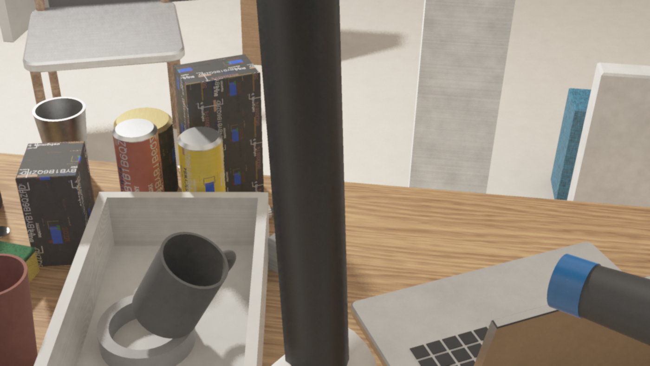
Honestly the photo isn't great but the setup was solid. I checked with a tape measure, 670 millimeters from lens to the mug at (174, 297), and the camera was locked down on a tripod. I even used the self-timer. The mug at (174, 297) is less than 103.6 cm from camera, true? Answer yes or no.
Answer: Yes.
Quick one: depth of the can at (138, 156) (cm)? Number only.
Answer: 83.1
